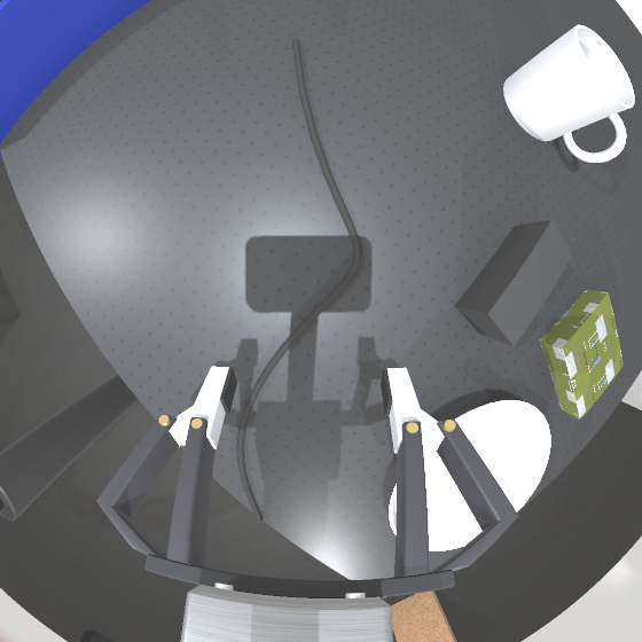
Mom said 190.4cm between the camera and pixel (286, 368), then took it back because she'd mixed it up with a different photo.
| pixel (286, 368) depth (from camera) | 23.2cm |
